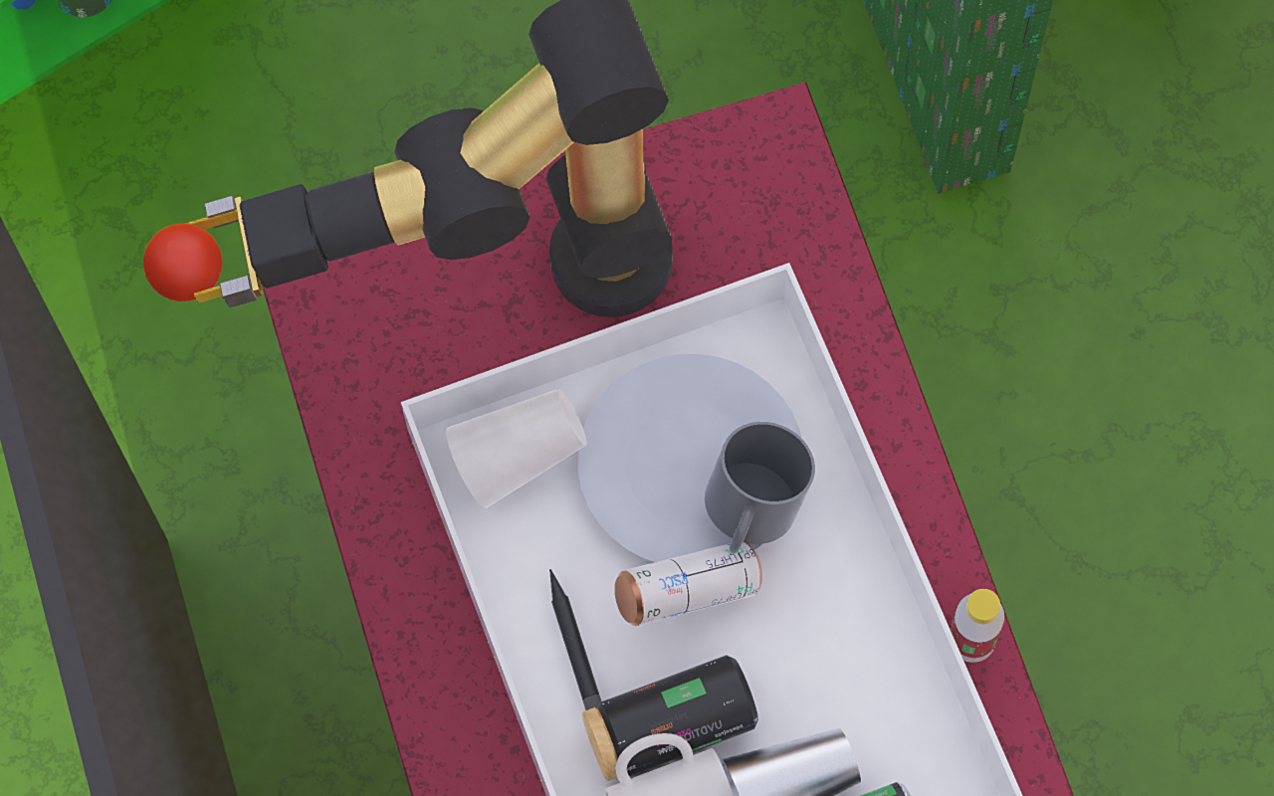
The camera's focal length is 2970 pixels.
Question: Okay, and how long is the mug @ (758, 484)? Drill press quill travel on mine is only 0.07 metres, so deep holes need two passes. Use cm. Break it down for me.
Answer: Distance ≈ 280.4 cm
Edges: (728, 547), (784, 427)
Size in the image = √((784 − 728)² + (547 − 427)²) = 132 px
Physical size = distance × size in the image / focal length = 280.4 × 132 / 2970 = 12.5 cm
